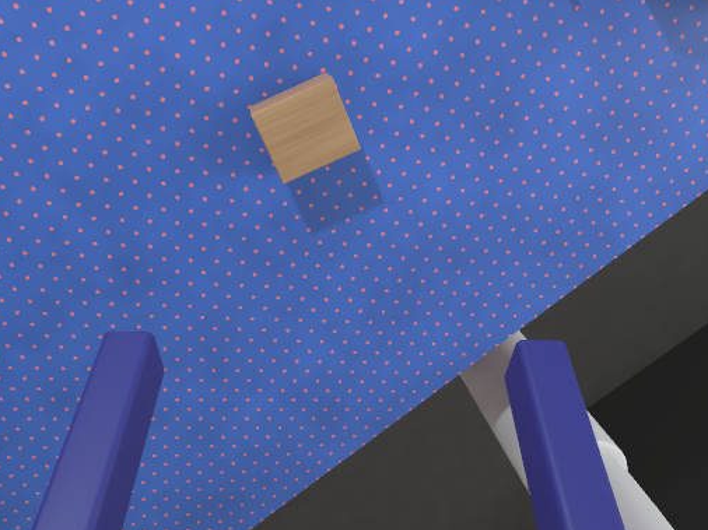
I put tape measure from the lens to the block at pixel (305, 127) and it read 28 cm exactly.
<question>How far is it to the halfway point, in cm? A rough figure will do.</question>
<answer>14</answer>
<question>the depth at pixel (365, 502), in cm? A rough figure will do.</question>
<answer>129</answer>
